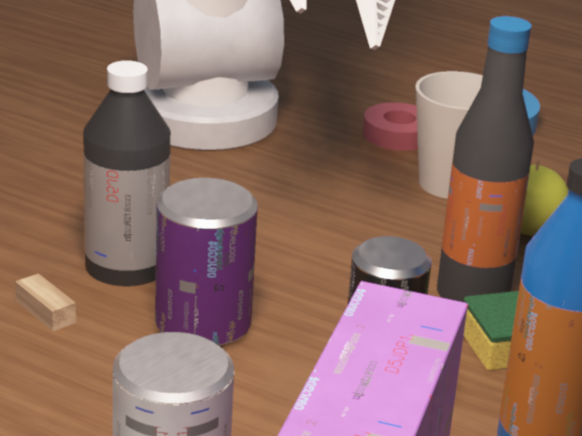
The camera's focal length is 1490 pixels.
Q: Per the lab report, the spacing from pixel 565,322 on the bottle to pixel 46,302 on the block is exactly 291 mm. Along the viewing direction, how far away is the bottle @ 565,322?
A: 695 mm
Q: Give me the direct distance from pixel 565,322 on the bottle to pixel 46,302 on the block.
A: 291 mm
